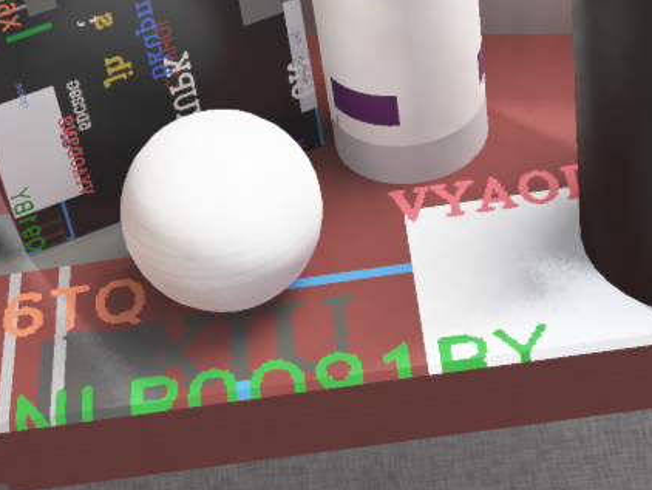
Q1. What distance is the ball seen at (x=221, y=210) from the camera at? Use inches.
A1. Depth: 17.8 in.

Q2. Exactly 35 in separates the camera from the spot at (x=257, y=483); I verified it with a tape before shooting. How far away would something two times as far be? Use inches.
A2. That would be 70 in.

